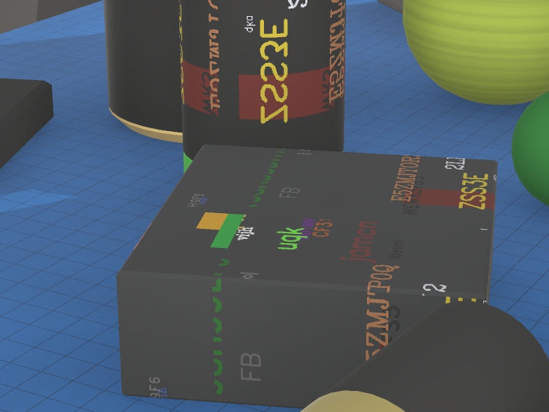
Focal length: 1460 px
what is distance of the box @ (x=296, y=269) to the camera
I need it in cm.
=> Roughly 30.6 cm.
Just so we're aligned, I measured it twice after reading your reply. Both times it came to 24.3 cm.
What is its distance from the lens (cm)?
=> 24.3 cm.
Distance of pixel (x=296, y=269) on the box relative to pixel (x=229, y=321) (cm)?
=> Roughly 1.4 cm.
